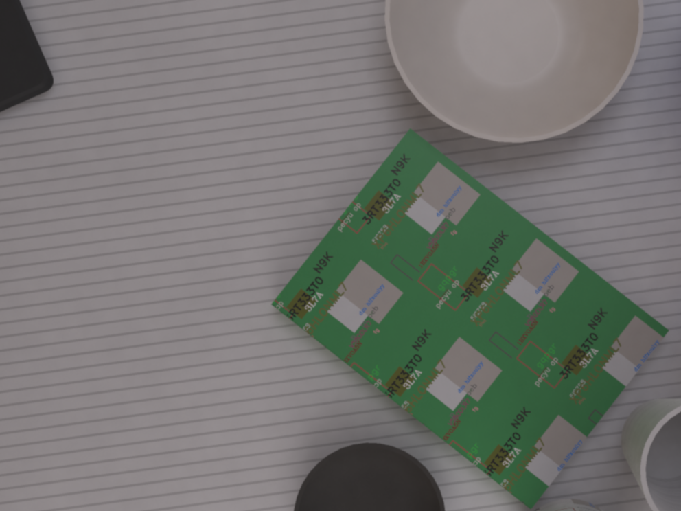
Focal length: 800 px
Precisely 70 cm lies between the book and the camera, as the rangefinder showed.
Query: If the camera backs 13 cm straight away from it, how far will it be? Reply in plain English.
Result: Going by the figure you gave, it's 83 cm.
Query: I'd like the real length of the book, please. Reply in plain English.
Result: Along its longest axis, the book measures 28.8 cm.
